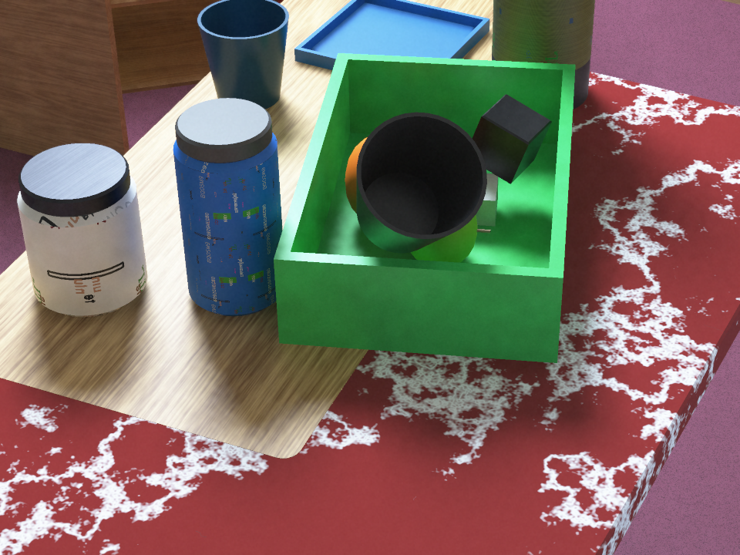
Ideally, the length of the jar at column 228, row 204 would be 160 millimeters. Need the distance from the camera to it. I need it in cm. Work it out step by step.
Physical size ≈ 16.0 cm
Opposite edges: (222, 98), (235, 316)
Size in pixels = √((235 - 222)² + (316 - 98)²) = 218 px
Focal length ≈ 1560 px
Depth = focal length × physical size / size in pixels = 1560 × 16.0 / 218 = 114.5 cm
